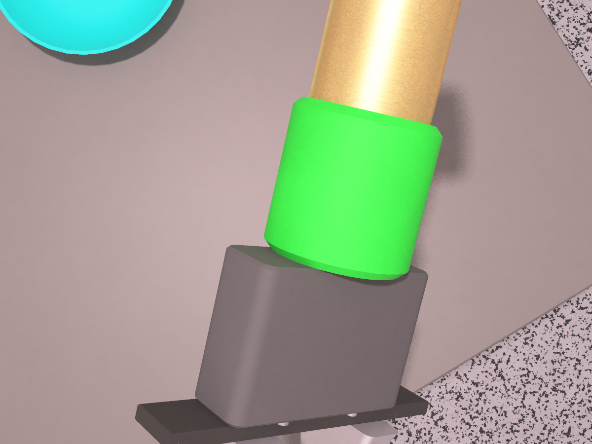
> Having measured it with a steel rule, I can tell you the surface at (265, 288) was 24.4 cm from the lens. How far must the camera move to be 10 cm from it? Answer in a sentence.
That would be 14.4 cm.
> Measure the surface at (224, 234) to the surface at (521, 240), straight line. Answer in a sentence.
The surface at (224, 234) and the surface at (521, 240) are 24.6 cm apart.
